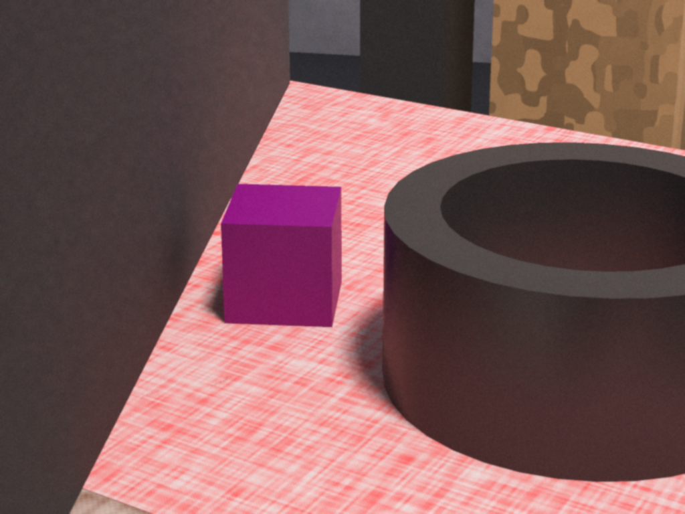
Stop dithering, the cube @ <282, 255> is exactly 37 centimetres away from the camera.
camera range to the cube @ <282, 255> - 37 centimetres
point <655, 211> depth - 36.4 centimetres
